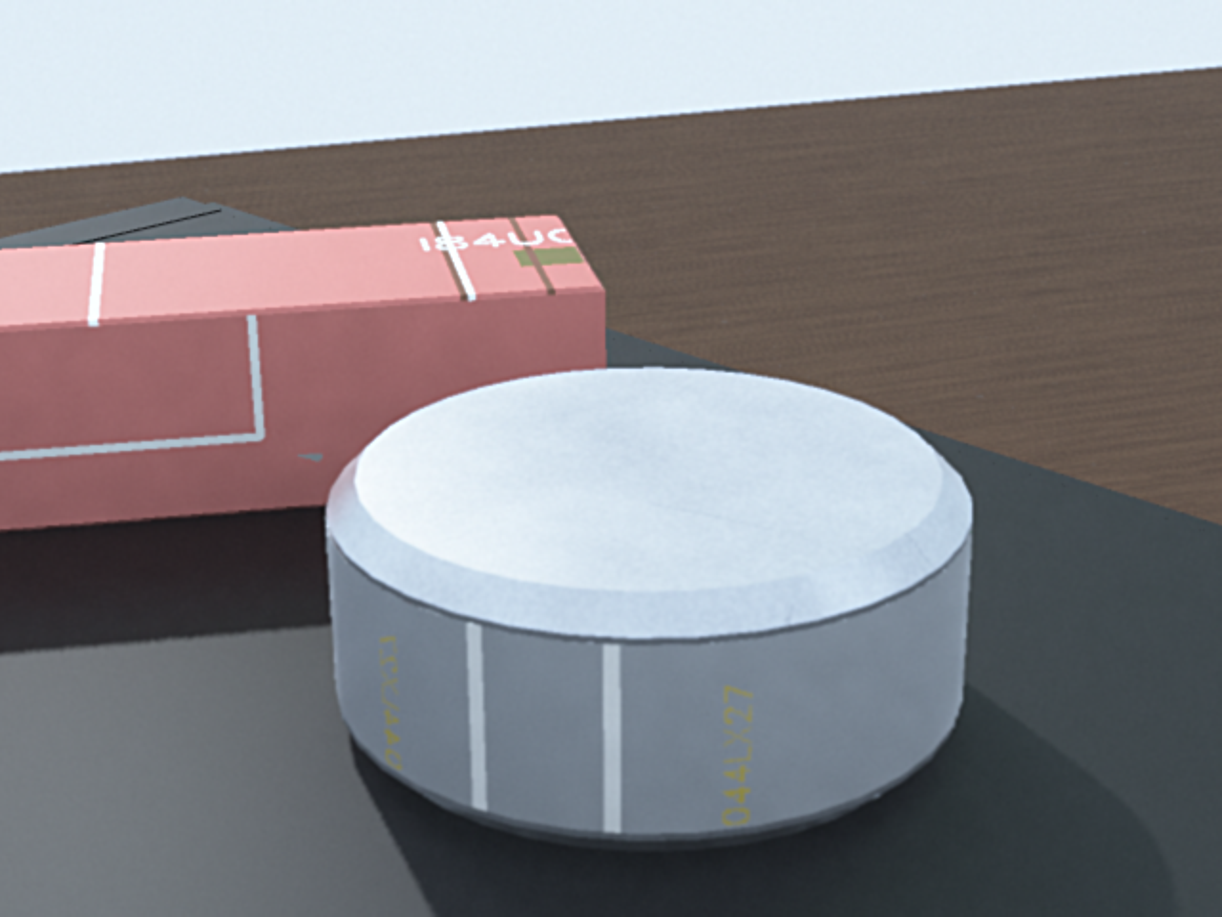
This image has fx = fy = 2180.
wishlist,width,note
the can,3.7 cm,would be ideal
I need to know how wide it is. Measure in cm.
approximately 8.1 cm
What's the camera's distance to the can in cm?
approximately 25.2 cm
